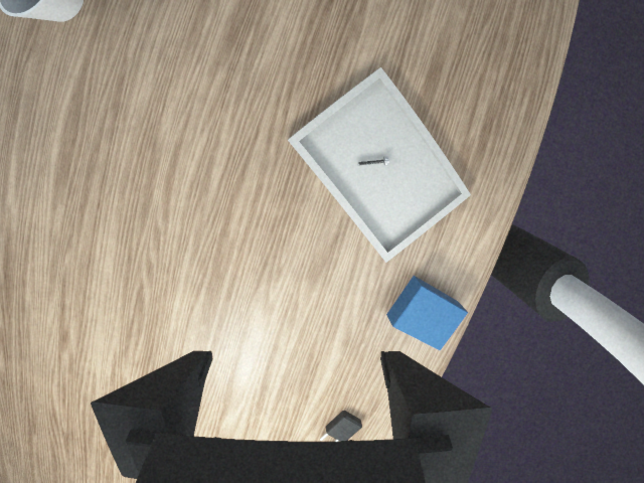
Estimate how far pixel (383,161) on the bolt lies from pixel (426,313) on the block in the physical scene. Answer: 17.2 cm.
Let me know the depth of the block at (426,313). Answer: 45.3 cm.
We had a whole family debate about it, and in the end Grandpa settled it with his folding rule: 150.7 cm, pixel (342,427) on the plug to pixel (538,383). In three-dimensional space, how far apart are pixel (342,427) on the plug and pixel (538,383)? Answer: 150.7 cm.
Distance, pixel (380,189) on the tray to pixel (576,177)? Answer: 129.8 cm.
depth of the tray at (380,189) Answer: 44 cm.
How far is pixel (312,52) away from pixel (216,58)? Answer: 9.7 cm.
